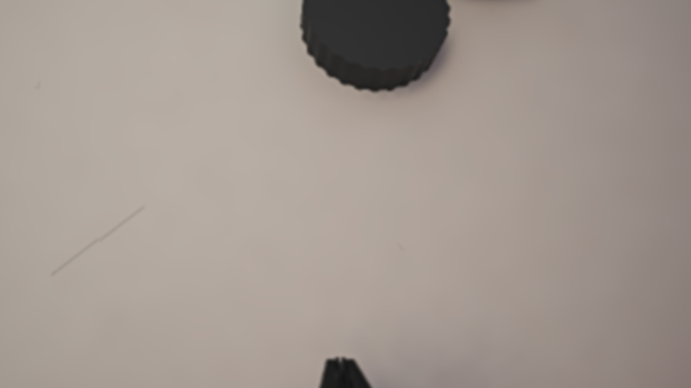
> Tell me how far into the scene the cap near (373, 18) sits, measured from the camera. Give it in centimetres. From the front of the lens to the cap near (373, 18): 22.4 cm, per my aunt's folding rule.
22.4 cm
